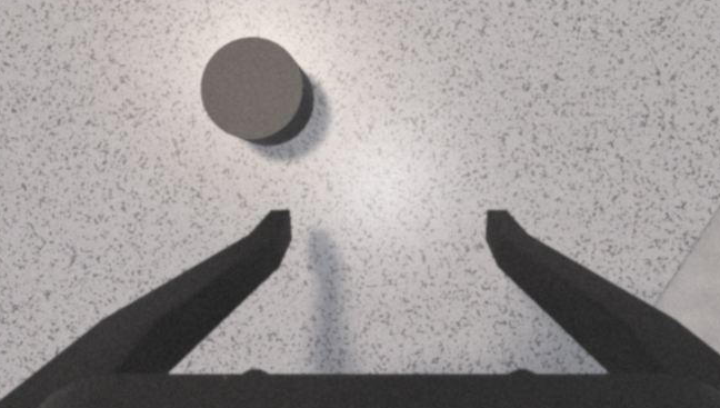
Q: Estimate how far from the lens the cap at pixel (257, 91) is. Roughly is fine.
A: 17 cm
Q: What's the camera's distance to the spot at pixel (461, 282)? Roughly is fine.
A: 19 cm
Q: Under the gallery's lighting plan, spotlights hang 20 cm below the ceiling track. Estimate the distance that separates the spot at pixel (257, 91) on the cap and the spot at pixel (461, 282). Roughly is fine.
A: 10 cm
